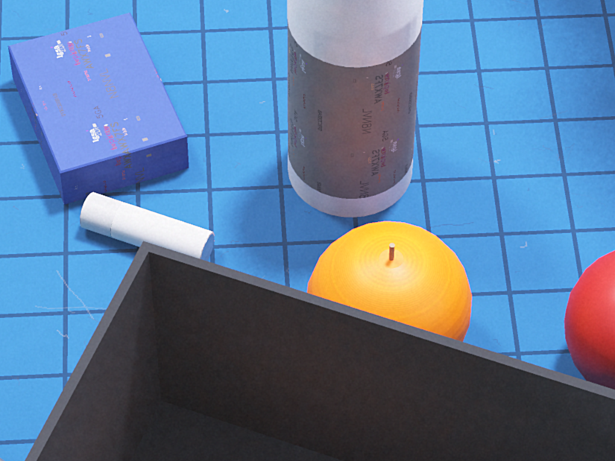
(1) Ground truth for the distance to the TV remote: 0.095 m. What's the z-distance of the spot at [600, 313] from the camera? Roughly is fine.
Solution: 1.04 m
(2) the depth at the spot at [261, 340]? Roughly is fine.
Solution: 1.01 m
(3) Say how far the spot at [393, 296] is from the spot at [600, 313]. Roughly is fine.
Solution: 0.09 m
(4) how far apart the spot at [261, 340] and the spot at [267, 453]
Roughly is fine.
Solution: 0.08 m
